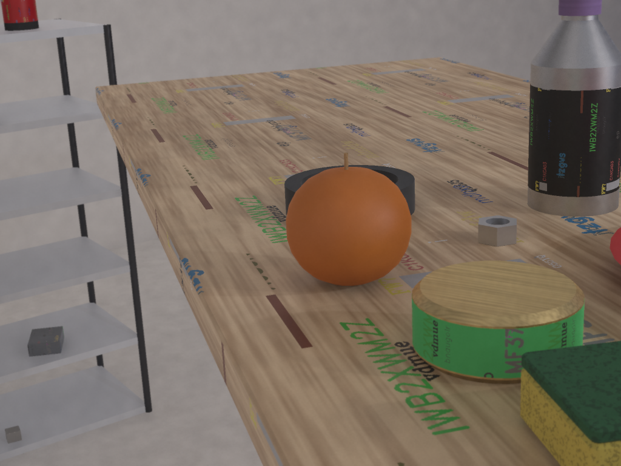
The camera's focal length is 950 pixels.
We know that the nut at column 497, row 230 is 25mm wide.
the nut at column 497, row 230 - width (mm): 25
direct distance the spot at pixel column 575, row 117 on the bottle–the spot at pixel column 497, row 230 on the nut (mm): 110
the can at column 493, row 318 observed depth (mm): 436
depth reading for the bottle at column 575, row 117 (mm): 674
